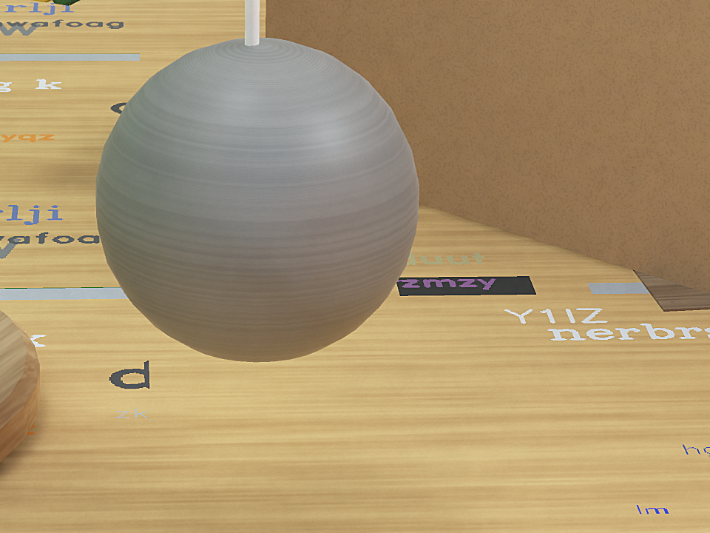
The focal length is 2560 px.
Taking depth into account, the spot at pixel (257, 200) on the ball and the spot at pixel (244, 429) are 11.9 cm apart.
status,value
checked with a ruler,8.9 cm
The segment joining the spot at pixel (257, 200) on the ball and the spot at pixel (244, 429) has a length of 8.9 cm.
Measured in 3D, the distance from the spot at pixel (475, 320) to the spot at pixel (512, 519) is 8.3 cm.
